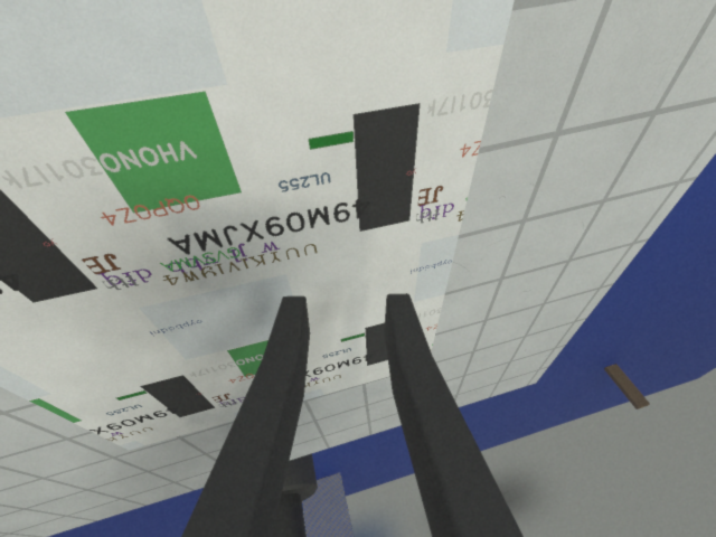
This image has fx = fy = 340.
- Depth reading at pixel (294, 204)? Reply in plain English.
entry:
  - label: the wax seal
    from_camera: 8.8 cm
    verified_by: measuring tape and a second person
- It's roughly 12.1 cm from the lens.
